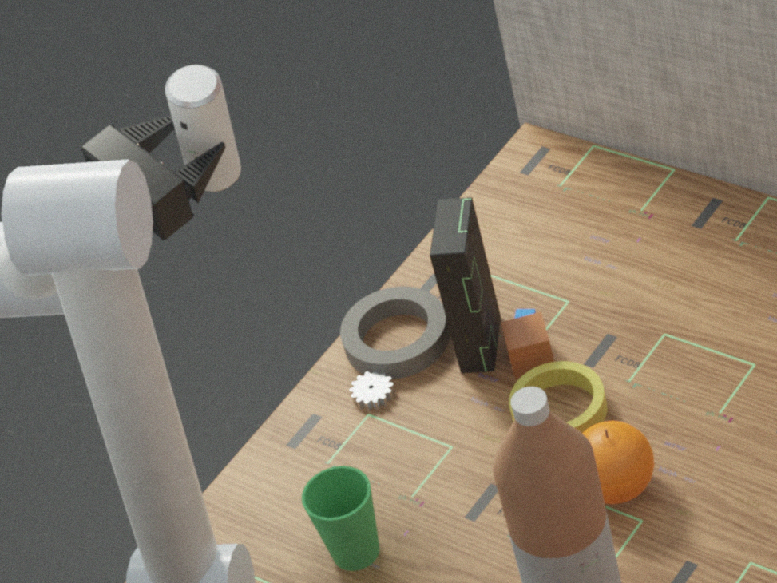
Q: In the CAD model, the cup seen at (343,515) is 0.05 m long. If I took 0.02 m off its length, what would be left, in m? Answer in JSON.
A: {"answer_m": 0.03}
